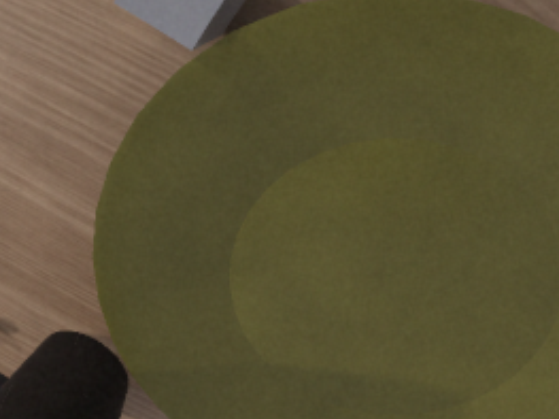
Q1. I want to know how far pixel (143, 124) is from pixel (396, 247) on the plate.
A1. 93 millimetres

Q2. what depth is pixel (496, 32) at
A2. 129 millimetres

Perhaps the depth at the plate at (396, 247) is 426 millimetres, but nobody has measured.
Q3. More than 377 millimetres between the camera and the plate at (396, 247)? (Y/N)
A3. N

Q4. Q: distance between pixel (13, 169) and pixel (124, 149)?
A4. 70 millimetres

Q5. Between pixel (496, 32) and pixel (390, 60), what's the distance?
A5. 30 millimetres

